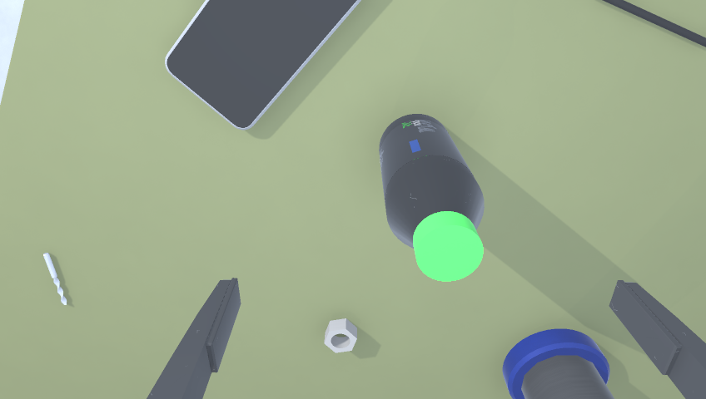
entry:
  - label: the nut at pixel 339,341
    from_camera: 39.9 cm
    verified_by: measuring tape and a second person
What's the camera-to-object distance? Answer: 39.9 cm.
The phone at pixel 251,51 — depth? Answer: 28.6 cm.
